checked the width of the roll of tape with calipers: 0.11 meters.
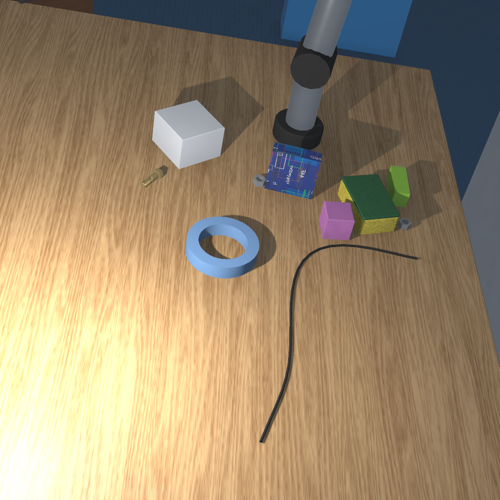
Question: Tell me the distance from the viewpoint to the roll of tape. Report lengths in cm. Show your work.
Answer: Real size = 11.0 cm, as given
Opposite edges: (186, 240), (257, 254)
Size in the image = √((257 − 186)² + (254 − 240)²) = 72 px
Focal length ≈ 880 px
Depth = focal length × real size ÷ size in the image = 880 × 11.0 ÷ 72 = 134.4 cm
